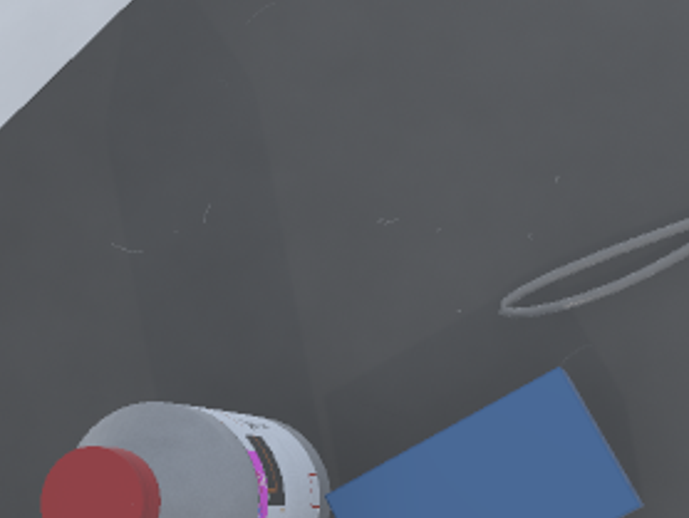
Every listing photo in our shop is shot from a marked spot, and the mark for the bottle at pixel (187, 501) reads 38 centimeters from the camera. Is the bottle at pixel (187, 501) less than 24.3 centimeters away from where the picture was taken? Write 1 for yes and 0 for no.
0

